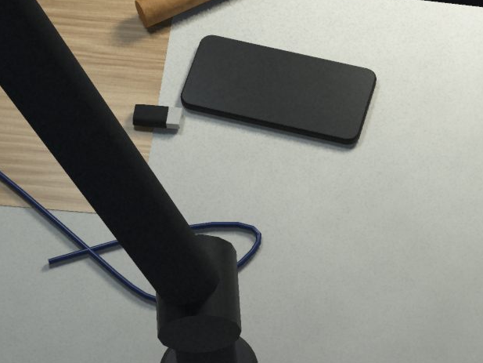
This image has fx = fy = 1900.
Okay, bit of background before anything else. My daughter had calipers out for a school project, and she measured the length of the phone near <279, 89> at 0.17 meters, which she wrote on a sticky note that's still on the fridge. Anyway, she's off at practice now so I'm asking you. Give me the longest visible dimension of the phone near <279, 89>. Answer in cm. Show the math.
Real size ≈ 17.0 cm (given)
No estimate is needed, so the answer is 17.0 cm.
